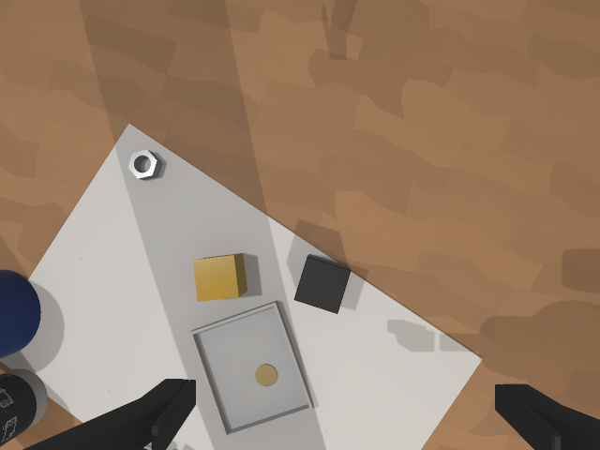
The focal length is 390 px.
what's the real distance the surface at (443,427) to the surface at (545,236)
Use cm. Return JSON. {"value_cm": 20.2}
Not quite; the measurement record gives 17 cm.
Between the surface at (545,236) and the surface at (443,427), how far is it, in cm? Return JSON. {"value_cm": 17}
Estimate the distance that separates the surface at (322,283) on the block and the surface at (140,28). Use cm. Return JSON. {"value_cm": 26.4}
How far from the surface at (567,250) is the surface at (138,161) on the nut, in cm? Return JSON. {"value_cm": 35}
